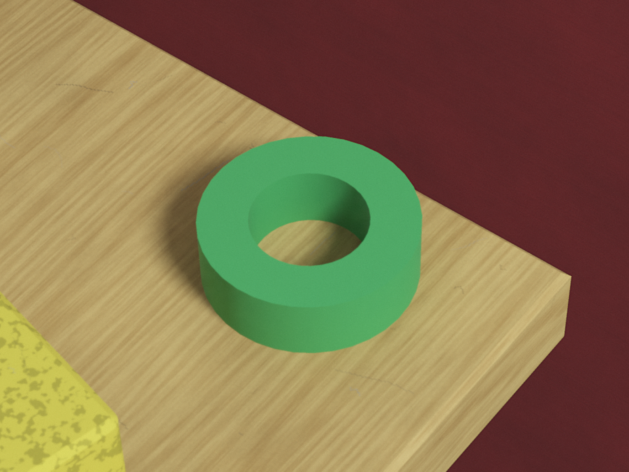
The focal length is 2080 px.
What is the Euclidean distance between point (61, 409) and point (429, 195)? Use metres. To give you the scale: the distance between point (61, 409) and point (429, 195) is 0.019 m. That 0.019 m doesn't fit this picture. I'd estimate 0.621 m.
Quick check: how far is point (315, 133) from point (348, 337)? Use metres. 0.587 m
